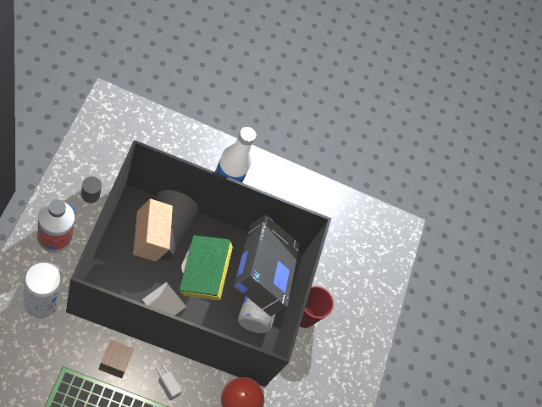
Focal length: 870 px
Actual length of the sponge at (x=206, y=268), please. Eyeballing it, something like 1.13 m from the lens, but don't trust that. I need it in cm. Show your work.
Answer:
Depth ≈ 156.2 cm
Endpoints: (199, 297), (213, 237)
Size in pixels = sqrt((213 - 199)^2 + (297 - 237)^2) = 62 px
Physical size = depth * size in pixels / focal length = 156.2 * 62 / 870 = 11.1 cm
